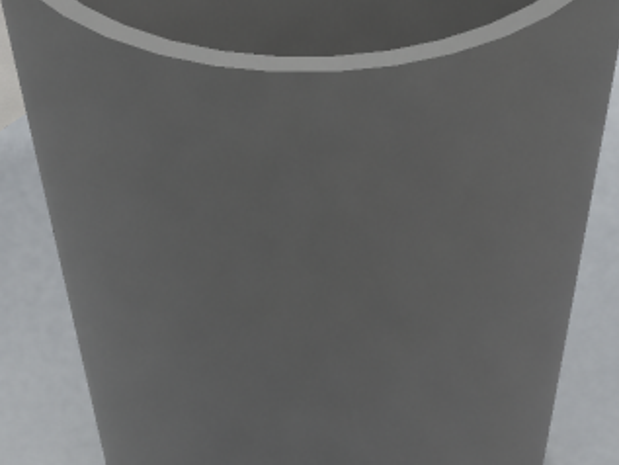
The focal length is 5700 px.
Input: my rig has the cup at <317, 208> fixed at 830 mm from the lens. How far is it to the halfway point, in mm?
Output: 415
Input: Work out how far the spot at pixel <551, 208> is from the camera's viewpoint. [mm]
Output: 854
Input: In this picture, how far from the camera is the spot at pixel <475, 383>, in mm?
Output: 866
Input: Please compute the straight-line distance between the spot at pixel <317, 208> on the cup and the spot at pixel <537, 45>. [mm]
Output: 40
